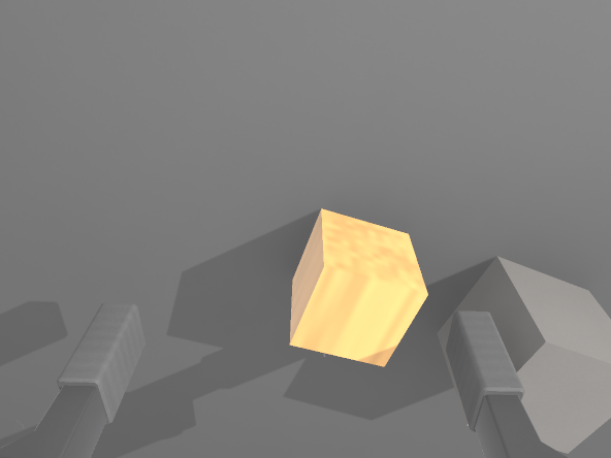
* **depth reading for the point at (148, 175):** 114mm
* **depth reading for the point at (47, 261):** 128mm
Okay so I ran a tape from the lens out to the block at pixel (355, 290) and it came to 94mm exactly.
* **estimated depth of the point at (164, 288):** 122mm
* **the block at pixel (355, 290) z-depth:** 94mm
